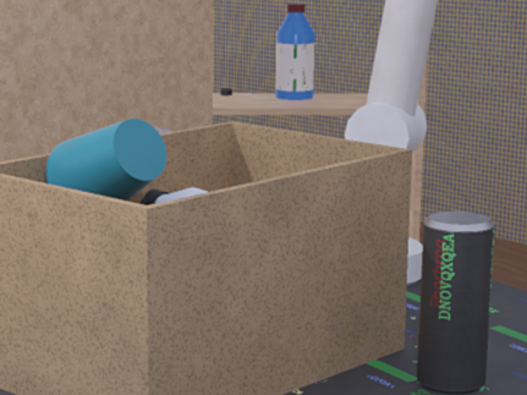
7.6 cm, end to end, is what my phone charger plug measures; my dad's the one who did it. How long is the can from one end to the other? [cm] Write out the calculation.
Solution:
Depth: about 110.4 cm
Edges: (450, 394), (459, 212)
Size in the image = sqrt((459 - 450)^2 + (394 - 212)^2) = 182 px
Focal length: about 1450 px
Real size = depth * size in the image / focal length = 110.4 * 182 / 1450 = 13.9 cm
